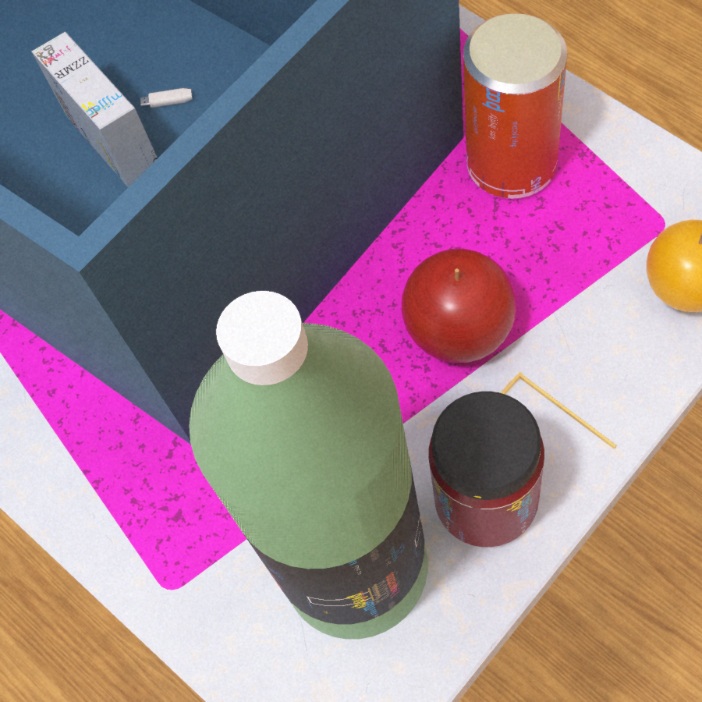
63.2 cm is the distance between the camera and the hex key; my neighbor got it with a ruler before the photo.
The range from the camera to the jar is 52.3 cm.
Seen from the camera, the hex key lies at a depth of 63.2 cm.
